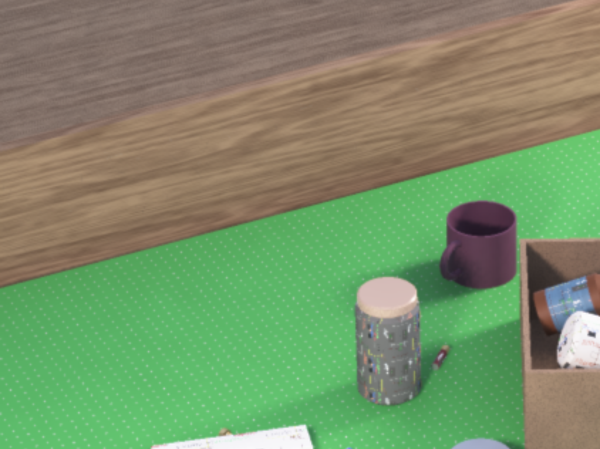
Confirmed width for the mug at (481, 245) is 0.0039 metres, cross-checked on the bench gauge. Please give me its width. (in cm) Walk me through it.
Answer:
0.0039 metres can't be right, so I'll go by the picture.
Depth: about 452.4 cm
Endpoints: (447, 244), (516, 244)
Apparent size = 516 - 447 = 69 px
Focal length: about 3520 px
Physical size = depth * apparent size / focal length = 452.4 * 69 / 3520 = 8.9 cm
